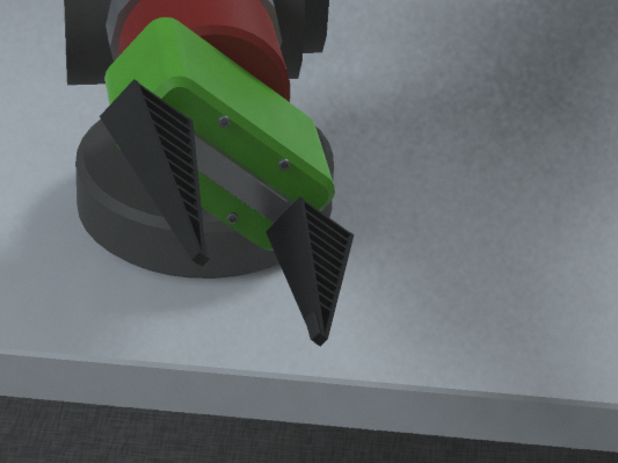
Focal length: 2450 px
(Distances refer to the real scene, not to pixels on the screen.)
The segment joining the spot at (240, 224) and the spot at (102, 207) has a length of 21.3cm.
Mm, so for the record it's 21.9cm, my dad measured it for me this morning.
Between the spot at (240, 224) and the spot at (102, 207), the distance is 21.9cm.
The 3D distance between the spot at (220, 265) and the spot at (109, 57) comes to 14.6cm.
